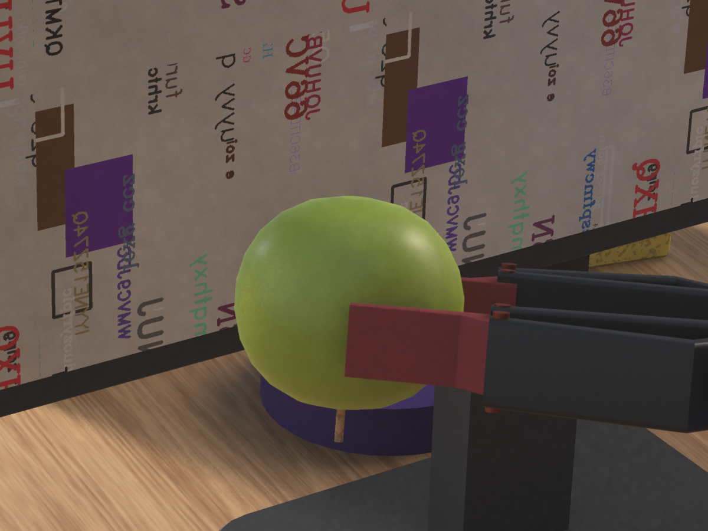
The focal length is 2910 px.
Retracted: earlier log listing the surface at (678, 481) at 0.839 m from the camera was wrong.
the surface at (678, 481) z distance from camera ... 1.26 m
